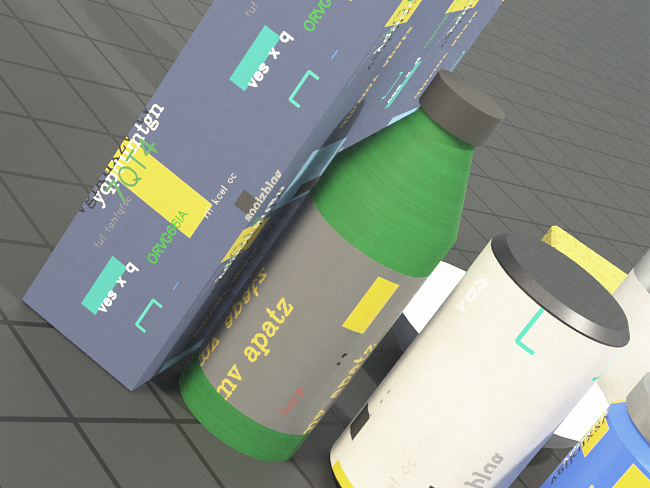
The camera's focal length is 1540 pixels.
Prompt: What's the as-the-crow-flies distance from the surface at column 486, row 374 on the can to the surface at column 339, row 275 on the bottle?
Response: 2.7 inches.

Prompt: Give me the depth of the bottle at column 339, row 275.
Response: 22.5 inches.

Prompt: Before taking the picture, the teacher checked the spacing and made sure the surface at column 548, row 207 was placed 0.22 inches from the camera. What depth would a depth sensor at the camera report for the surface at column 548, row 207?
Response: That 0.22 inches doesn't fit this picture. I'd estimate 45.7 inches.

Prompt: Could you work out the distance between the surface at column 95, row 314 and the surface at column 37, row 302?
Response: 1 inch.

